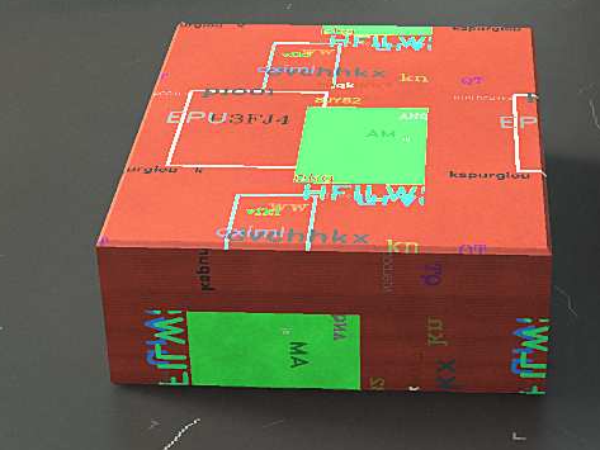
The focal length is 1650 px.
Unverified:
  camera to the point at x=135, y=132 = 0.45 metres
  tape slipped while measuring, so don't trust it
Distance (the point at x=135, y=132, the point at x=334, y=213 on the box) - 0.097 metres.
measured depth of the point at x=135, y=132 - 0.351 metres.
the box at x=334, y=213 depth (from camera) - 0.264 metres.
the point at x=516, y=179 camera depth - 0.272 metres.
